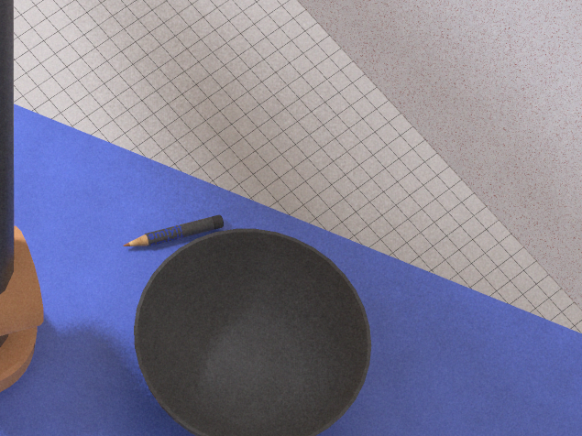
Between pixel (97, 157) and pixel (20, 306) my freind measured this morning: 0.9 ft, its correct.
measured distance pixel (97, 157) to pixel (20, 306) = 0.9 ft.
